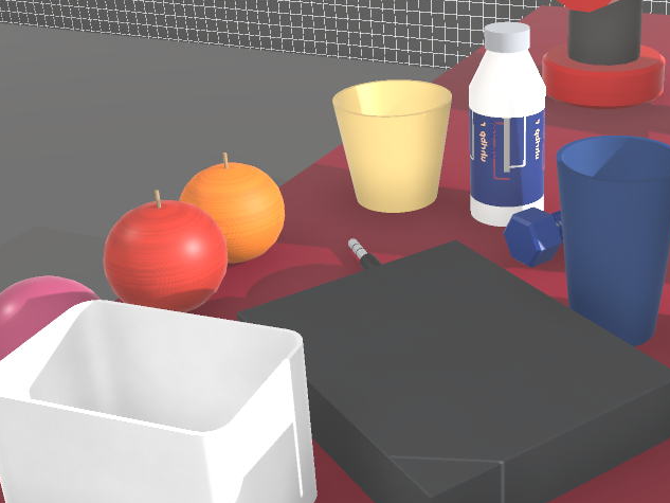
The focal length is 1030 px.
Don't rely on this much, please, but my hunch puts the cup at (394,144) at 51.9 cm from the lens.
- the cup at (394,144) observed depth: 70 cm
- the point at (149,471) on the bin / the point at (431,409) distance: 12.7 cm
